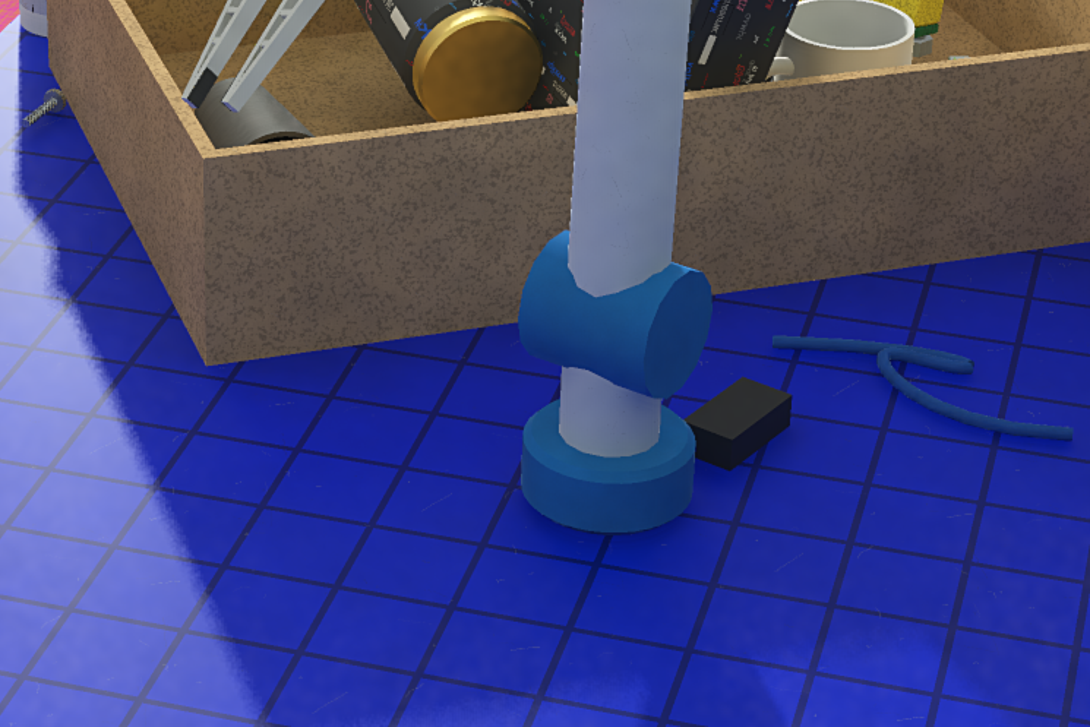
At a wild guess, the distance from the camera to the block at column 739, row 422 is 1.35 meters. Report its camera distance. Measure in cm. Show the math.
Physical size ≈ 3.4 cm
Edge pixels: (719, 394), (760, 448)
Size in pixels = √((760 - 719)² + (448 - 394)²) = 68 px
Focal length ≈ 3050 px
Depth = focal length · physical size / size in pixels = 3050 · 3.4 / 68 = 152.5 cm
